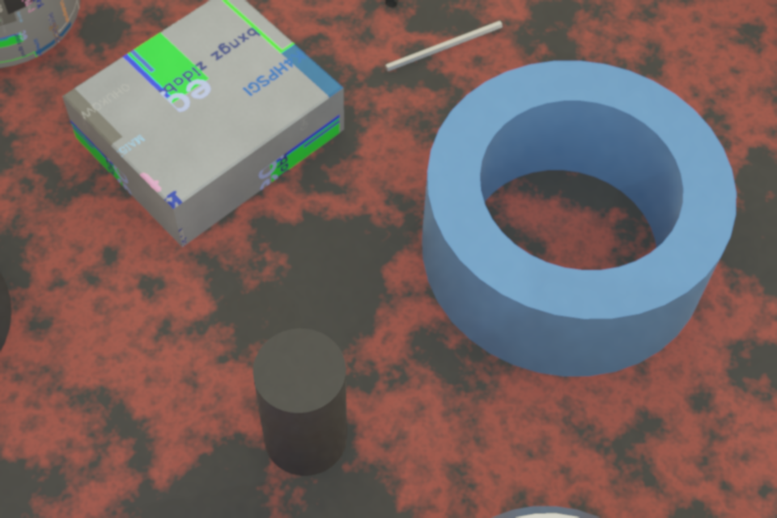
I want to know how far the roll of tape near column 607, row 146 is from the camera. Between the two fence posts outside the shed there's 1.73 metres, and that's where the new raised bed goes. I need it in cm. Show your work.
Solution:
Actual size ~ 11.2 cm
Opposite edges: (431, 149), (706, 283)
Size in the image = sqrt((706 - 431)**2 + (283 - 149)**2) = 306 px
Focal length ~ 1270 px
Distance from the camera = focal length * actual size / size in the image = 1270 * 11.2 / 306 = 46.5 cm
